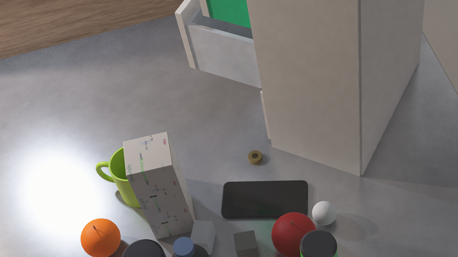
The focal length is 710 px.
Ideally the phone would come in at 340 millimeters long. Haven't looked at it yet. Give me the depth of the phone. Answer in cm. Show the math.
Actual size ≈ 14.7 cm
Endpoints: (222, 199), (307, 198)
Size in the image = √((307 - 222)² + (199 - 198)²) = 85 px
Distance = focal length · actual size / size in the image = 710 · 14.7 / 85 = 122.8 cm
